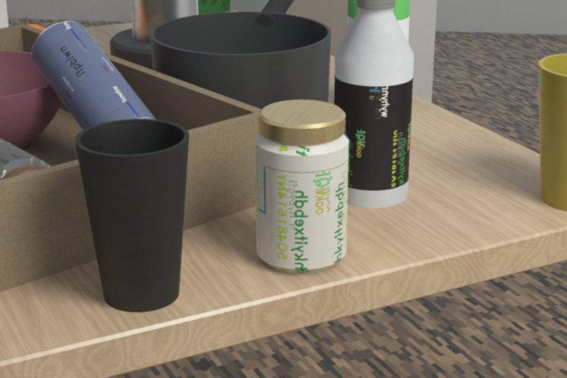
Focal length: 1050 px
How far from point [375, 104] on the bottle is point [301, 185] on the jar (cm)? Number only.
13.6
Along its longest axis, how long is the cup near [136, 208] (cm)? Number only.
12.7
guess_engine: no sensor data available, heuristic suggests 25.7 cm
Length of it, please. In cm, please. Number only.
12.7
